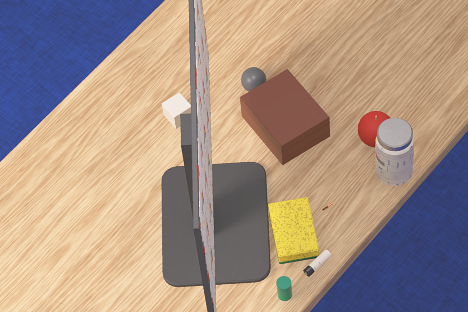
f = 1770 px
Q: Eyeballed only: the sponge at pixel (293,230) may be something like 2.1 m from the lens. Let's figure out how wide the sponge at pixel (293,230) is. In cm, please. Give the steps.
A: Depth ≈ 277.7 cm
Edges: (273, 234), (313, 226)
Size in the image = √((313 − 273)² + (234 − 226)²) = 41 px
Physical size = depth × size in the image / focal length = 277.7 × 41 / 1770 = 6.4 cm
